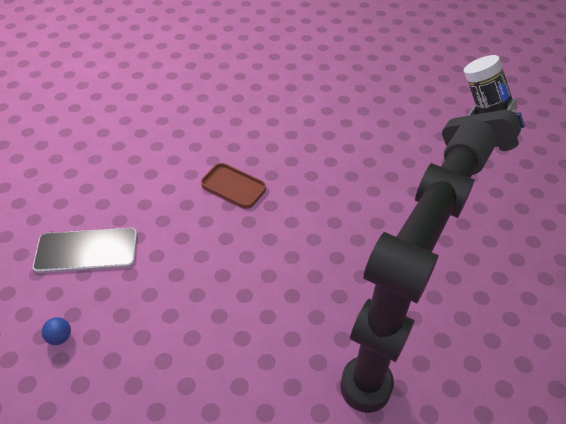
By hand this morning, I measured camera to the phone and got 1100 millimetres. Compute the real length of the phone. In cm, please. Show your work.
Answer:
Distance: about 110.0 cm (as stated)
Endpoints: (35, 253), (135, 247)
Size in pixels = sqrt((135 - 35)^2 + (253 - 247)^2) = 100 px
Focal length: about 580 px
Physical size = distance * size in pixels / focal length = 110.0 * 100 / 580 = 19.0 cm
